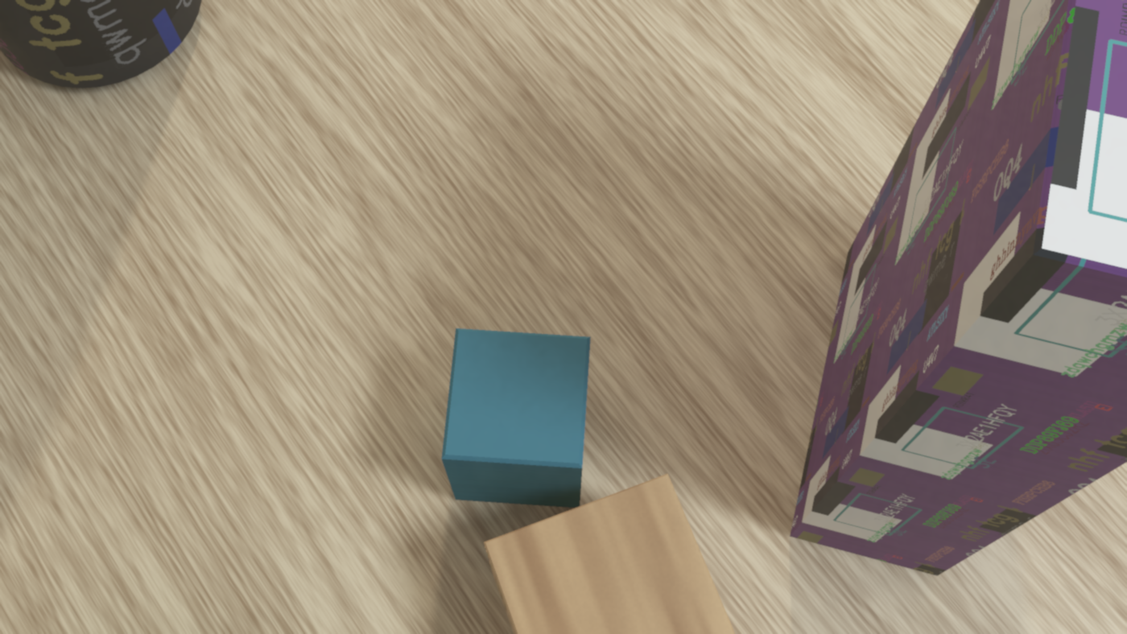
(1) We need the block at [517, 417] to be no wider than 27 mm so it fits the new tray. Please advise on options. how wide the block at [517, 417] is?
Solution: I'd estimate 34 mm.
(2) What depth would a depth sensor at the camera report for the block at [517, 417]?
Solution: 291 mm from the camera.
